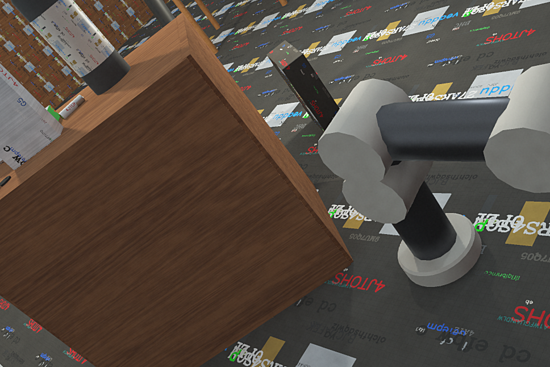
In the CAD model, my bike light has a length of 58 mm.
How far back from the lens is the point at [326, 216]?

Maybe 1115 mm.

